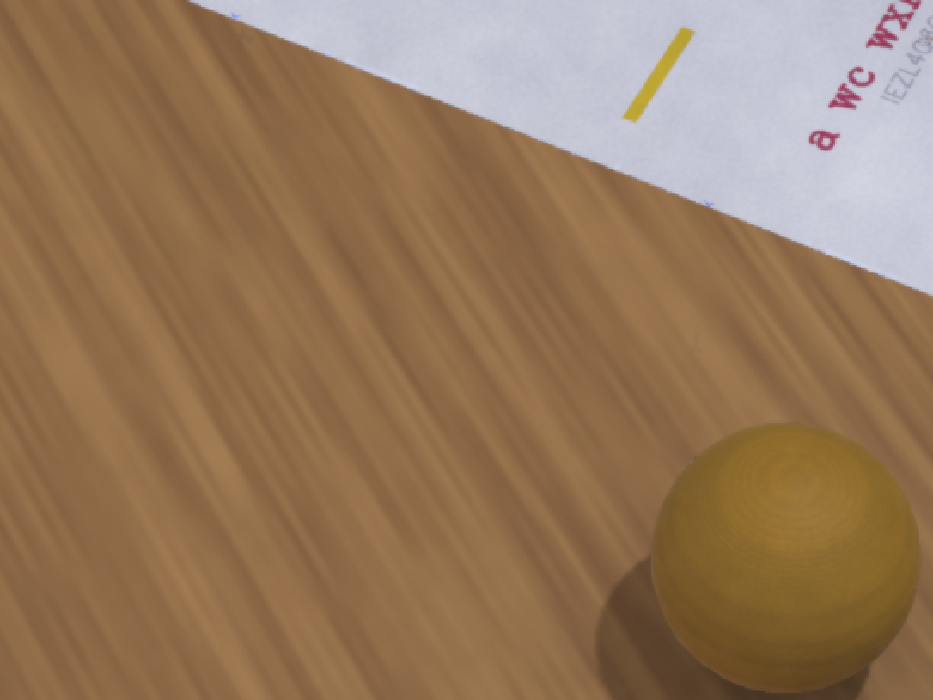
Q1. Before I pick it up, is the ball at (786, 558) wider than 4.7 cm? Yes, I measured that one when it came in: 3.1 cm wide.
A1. no

